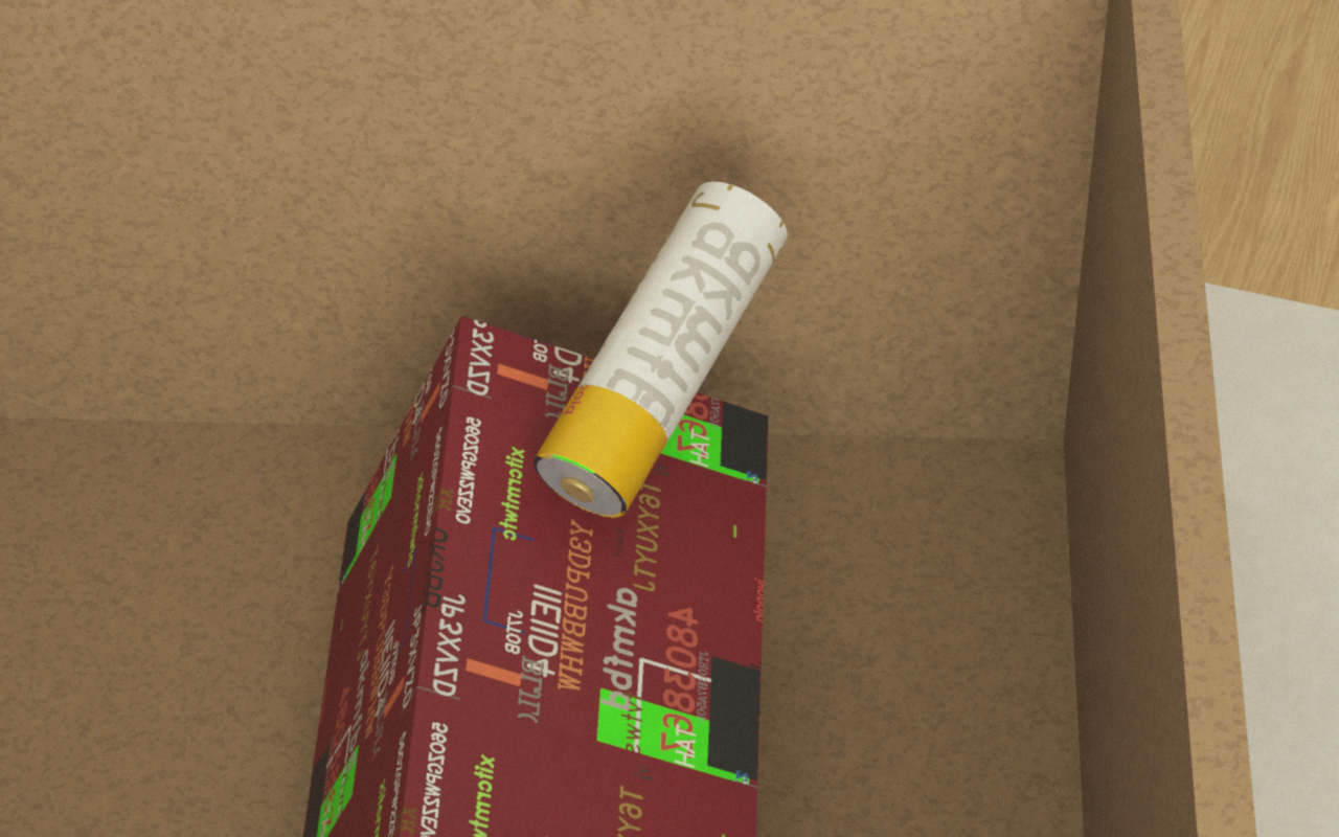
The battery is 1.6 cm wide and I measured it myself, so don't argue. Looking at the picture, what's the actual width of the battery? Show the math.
Physical span ≈ 1.6 cm (from the question)
No estimate is needed, so the answer is 1.6 cm.
